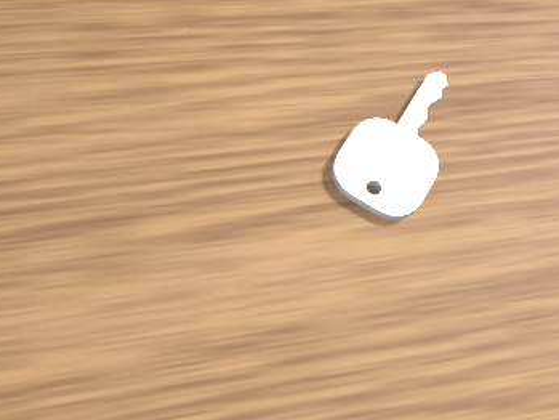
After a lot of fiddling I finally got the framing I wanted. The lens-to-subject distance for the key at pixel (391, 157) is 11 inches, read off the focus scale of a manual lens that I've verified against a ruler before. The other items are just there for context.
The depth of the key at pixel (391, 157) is 11 inches.
